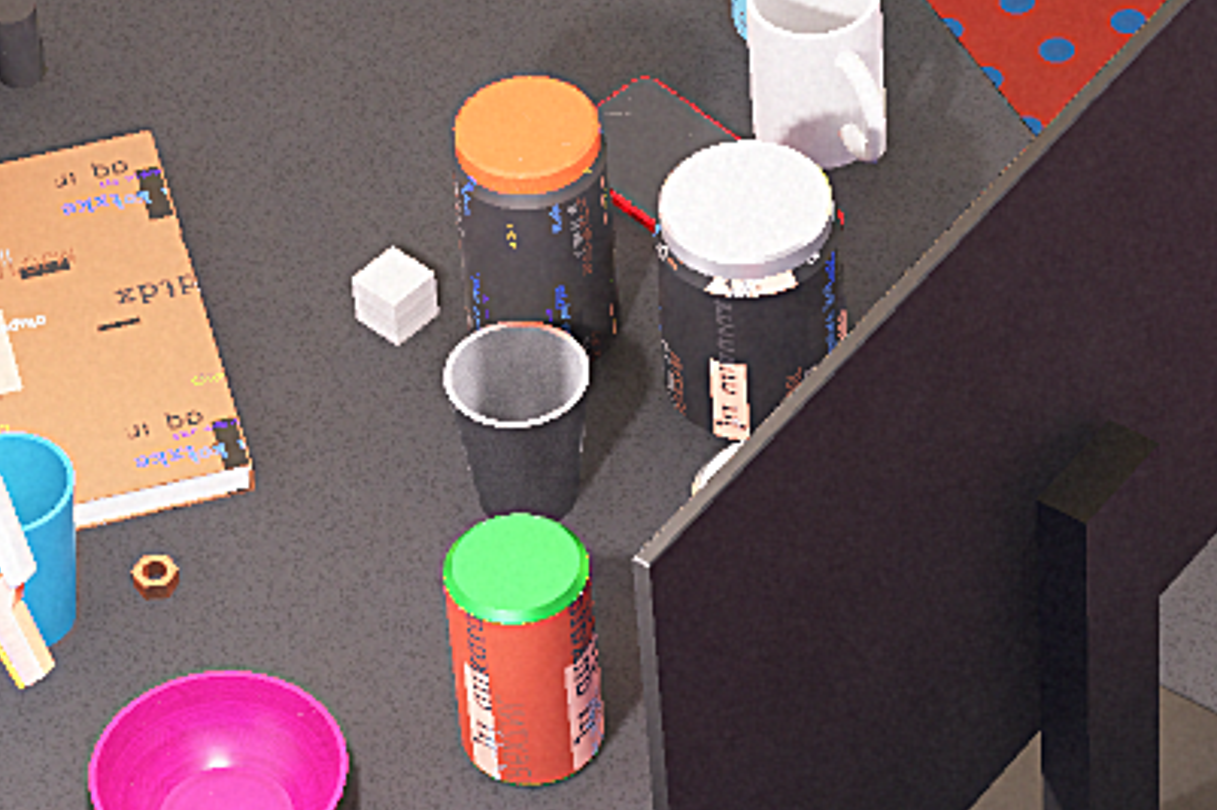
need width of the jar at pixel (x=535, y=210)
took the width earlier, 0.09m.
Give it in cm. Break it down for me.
True span ≈ 9.0 cm (your figure)
No estimate is needed, so the answer is 9.0 cm.
